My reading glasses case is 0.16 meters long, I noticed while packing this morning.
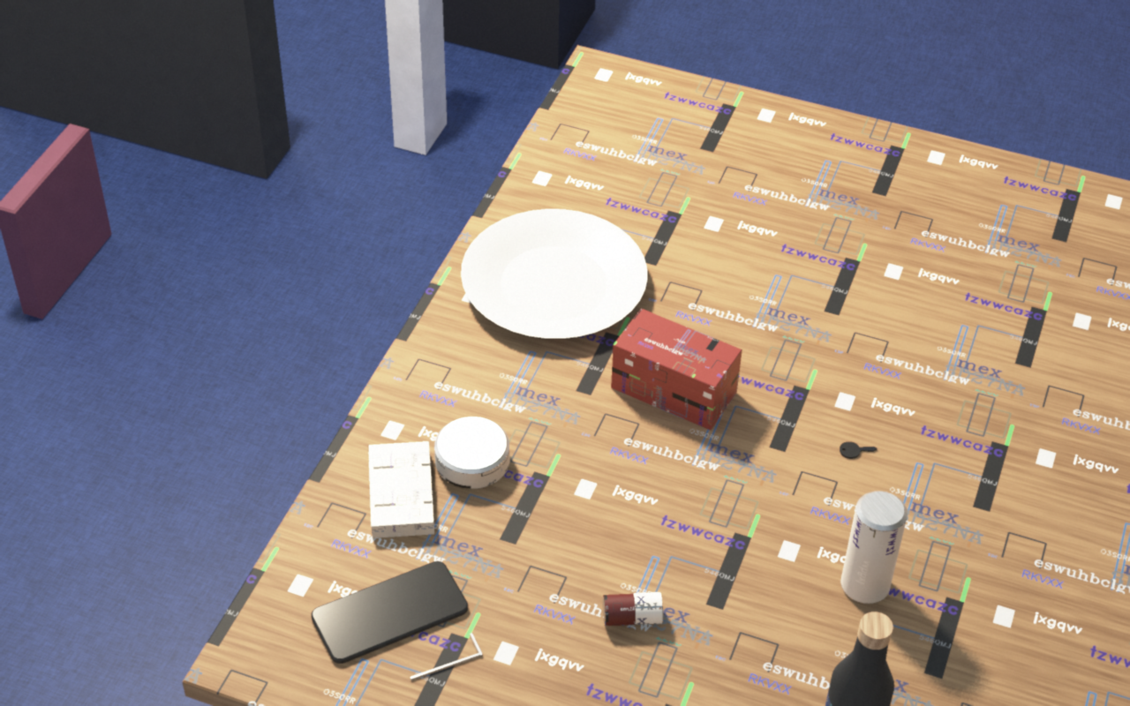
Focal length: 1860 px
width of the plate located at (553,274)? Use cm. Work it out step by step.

Depth ≈ 231.9 cm
Edge pixels: (462, 273), (646, 273)
Size in the image = 646 - 462 = 184 px
Actual size = depth * size in the image / focal length = 231.9 * 184 / 1860 = 22.9 cm
